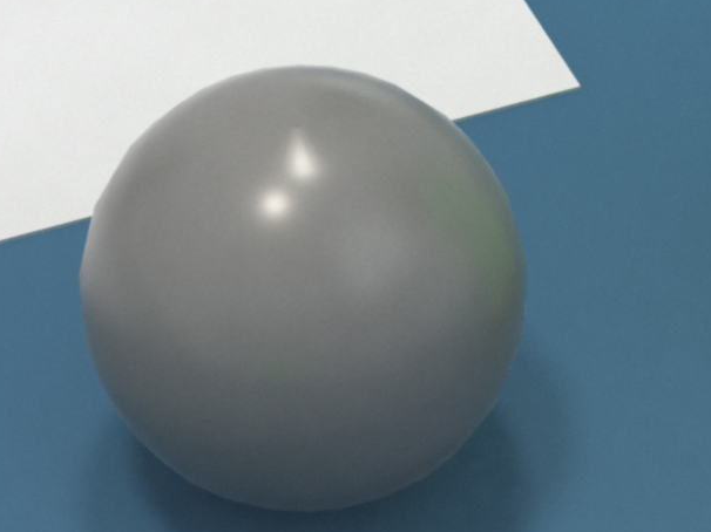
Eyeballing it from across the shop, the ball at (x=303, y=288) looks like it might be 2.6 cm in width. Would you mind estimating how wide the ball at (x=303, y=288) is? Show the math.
Depth ≈ 39.5 cm
Edge pixels: (82, 310), (525, 266)
Apparent span = √((525 - 82)² + (310 - 266)²) = 445 px
Focal length ≈ 3180 px
Real span = depth × apparent span / focal length = 39.5 × 445 / 3180 = 5.5 cm
